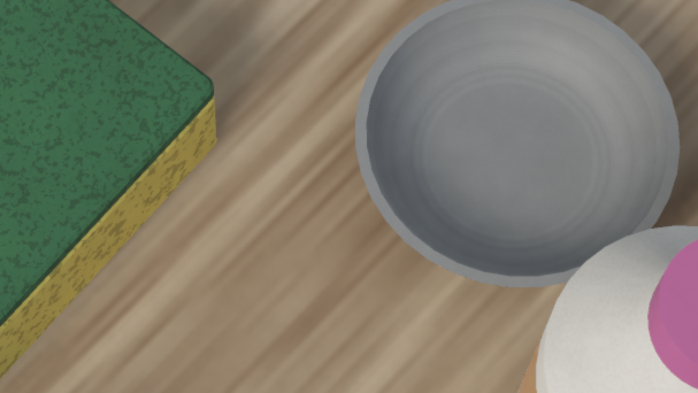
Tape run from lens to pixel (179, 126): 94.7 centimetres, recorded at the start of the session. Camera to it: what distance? 94.7 centimetres
